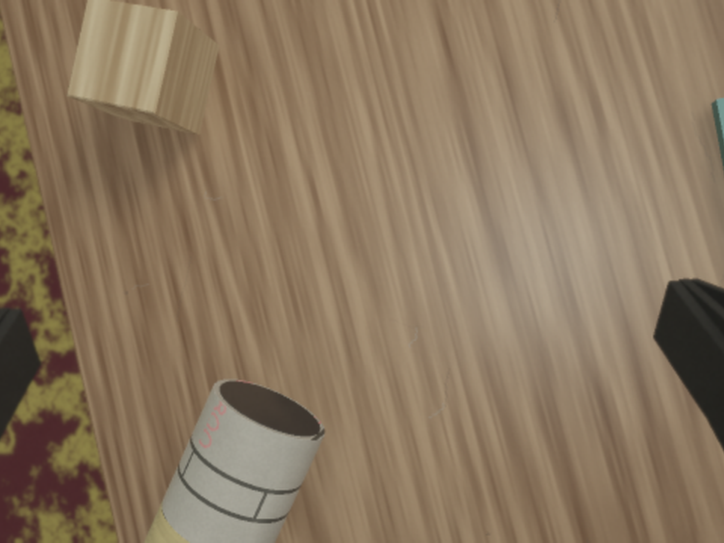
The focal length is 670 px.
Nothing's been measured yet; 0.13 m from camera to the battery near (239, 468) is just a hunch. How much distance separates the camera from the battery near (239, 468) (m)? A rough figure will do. 0.17 m.
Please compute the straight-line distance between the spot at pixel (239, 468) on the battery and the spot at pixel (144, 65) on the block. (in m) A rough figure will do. 0.11 m.
